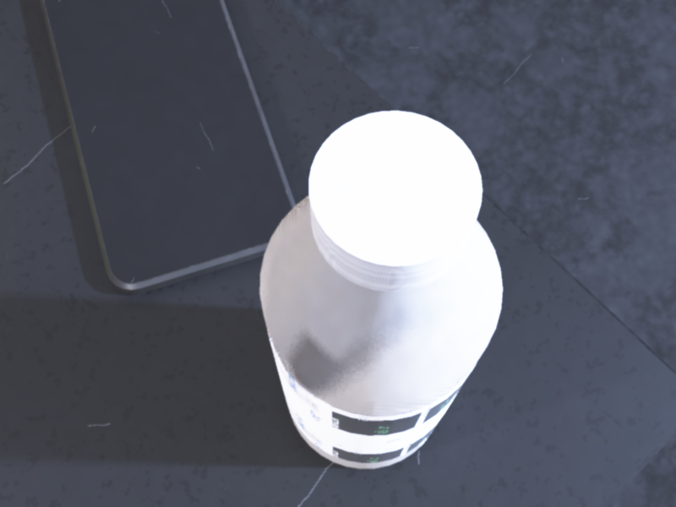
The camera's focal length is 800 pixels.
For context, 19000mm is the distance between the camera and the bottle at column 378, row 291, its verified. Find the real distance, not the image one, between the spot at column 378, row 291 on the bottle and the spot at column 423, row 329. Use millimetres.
15mm
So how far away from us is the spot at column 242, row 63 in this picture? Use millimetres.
329mm
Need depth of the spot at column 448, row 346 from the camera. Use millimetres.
167mm
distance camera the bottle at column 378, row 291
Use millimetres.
It looks closer to 150mm, so I'd double-check that 19000mm.
